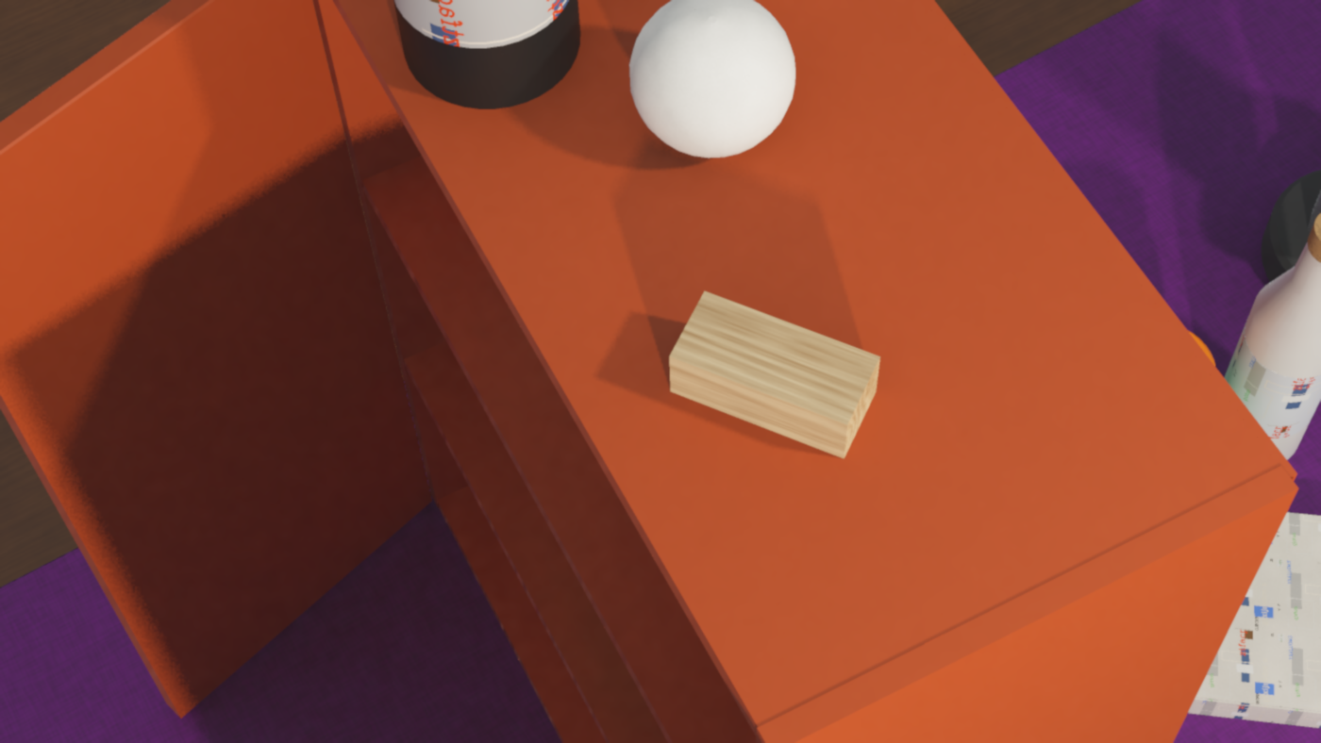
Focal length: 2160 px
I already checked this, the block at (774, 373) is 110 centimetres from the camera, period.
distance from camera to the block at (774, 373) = 110 centimetres
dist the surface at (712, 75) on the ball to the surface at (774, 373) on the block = 16.6 centimetres
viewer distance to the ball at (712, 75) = 114.3 centimetres
